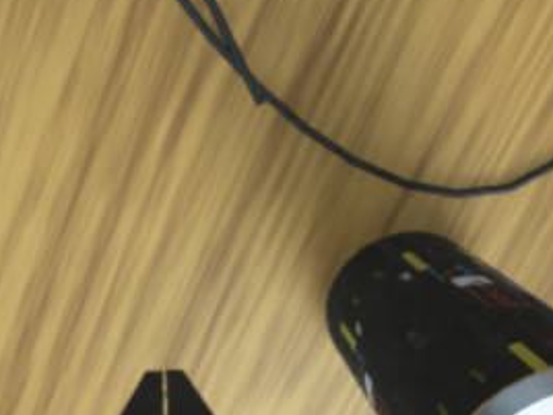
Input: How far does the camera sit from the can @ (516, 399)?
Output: 6.9 in
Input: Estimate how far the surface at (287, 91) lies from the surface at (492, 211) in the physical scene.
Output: 3.9 in
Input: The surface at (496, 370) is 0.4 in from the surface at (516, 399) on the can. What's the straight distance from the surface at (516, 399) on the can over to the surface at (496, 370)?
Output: 0.4 in
